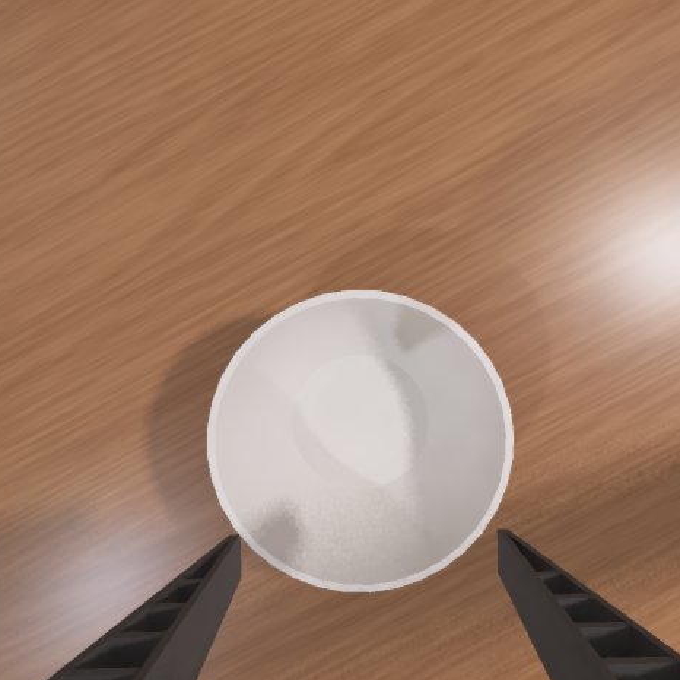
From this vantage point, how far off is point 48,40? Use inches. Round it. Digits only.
10
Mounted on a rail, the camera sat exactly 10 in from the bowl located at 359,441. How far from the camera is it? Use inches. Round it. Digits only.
10
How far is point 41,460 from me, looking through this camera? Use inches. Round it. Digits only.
10
